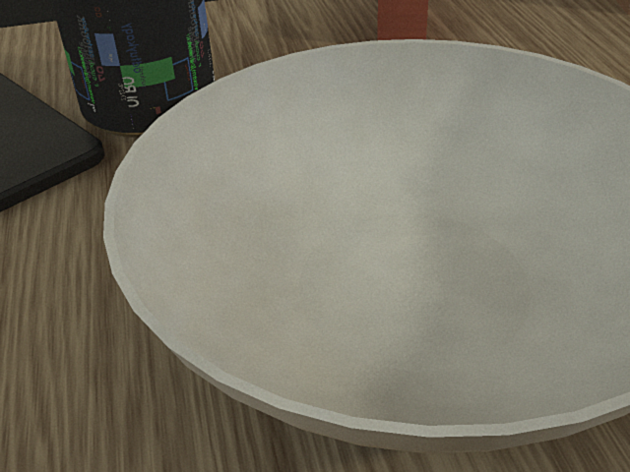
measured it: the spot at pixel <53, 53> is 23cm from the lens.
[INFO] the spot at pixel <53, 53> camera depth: 23cm
